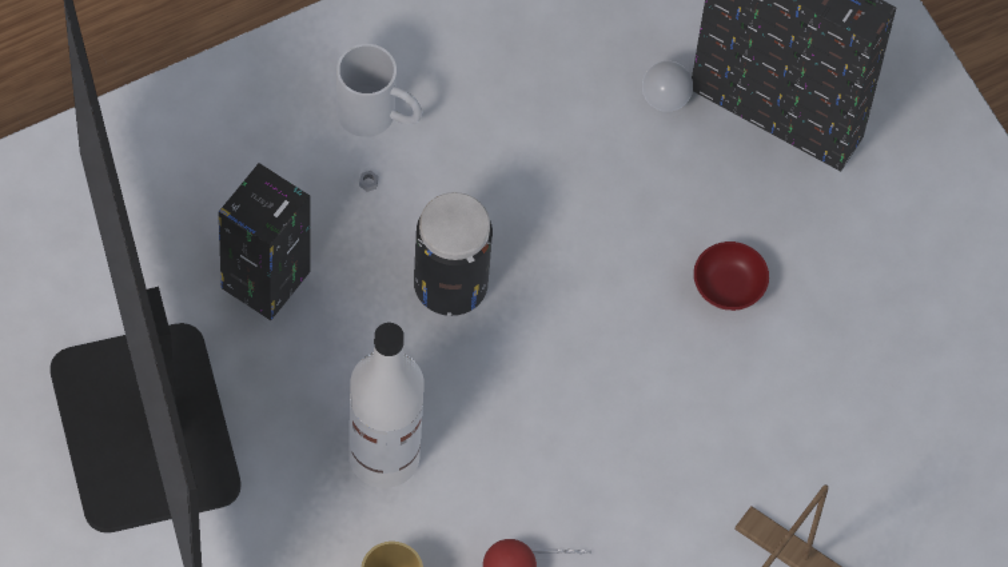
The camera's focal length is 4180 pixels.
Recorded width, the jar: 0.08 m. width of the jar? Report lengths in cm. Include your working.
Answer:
Actual size = 8.0 cm (as stated)
Answer: 8.0 cm
